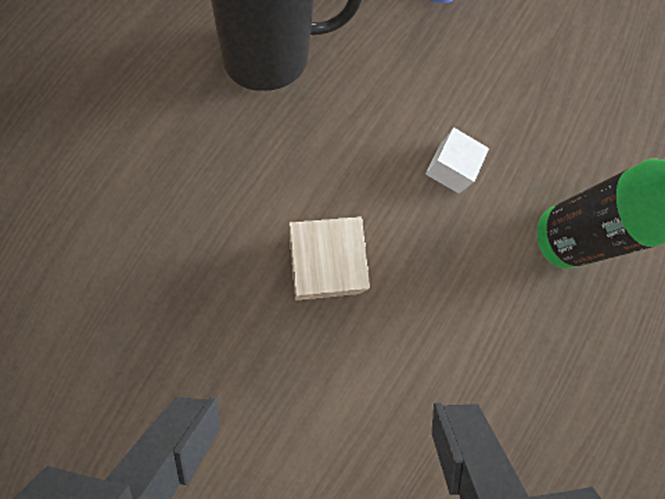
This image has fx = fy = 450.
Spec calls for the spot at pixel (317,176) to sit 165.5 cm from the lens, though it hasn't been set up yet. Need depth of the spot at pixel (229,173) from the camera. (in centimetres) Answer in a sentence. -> The camera sees the spot at pixel (229,173) at a depth of 31.6 cm.
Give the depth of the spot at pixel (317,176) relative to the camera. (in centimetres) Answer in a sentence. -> In camera coordinates, the spot at pixel (317,176) has a depth of 32.2 cm.
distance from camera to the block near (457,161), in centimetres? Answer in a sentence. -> The camera is separated from the block near (457,161) by 30.3 cm.
